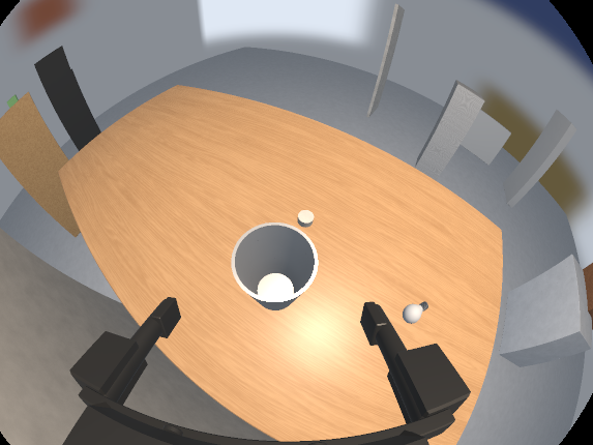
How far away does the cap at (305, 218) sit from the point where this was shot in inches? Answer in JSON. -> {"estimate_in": 12}
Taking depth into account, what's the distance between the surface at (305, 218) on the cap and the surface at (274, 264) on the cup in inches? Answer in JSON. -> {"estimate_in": 3}
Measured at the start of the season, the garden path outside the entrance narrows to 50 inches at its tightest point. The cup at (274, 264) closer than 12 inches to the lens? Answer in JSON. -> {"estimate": true}
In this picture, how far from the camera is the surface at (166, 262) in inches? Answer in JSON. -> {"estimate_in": 10}
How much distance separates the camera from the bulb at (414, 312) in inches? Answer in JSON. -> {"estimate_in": 9}
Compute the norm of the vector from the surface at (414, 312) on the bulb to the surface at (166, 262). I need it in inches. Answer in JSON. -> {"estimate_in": 13}
